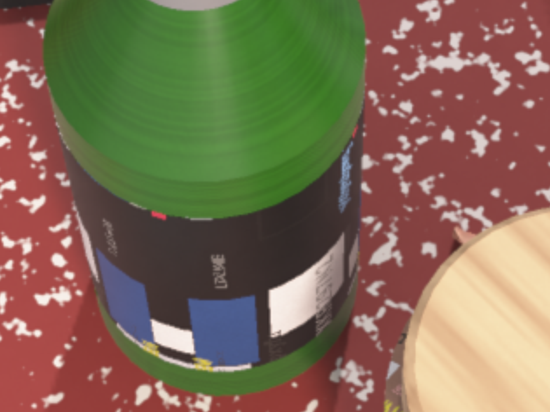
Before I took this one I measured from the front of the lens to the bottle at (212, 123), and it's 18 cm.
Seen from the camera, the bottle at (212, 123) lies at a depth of 18 cm.
